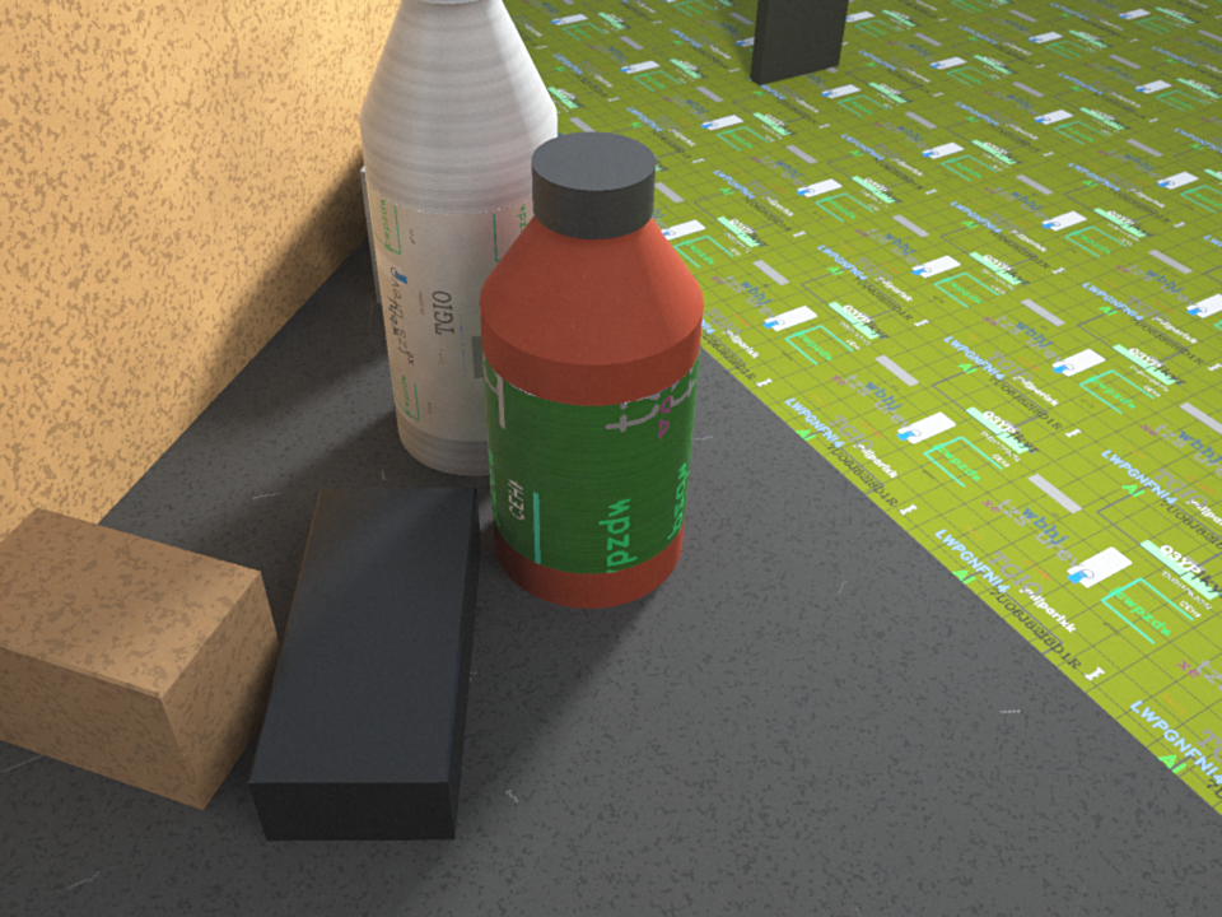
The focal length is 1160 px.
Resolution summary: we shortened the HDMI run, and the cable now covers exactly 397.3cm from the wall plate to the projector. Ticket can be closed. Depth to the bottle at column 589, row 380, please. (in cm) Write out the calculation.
Actual size ≈ 5.6 cm
Edge pixels: (484, 369), (698, 369)
Size in pixels = 698 - 484 = 214 px
Depth = focal length * actual size / size in pixels = 1160 * 5.6 / 214 = 30.4 cm
